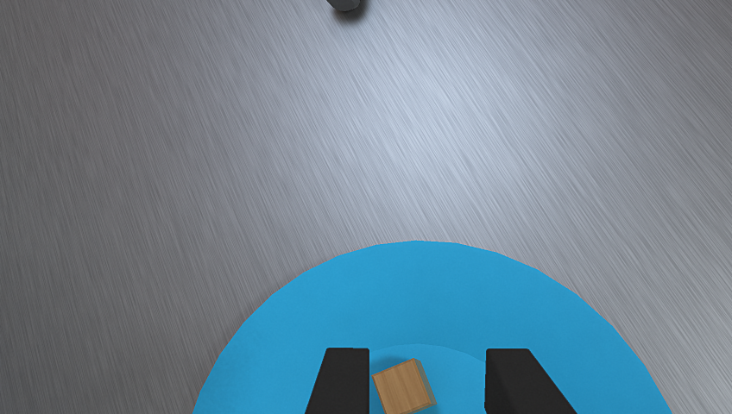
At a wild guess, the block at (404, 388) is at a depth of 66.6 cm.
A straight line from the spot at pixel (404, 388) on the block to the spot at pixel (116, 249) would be 20.4 cm long.
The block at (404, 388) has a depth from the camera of 28.1 cm.
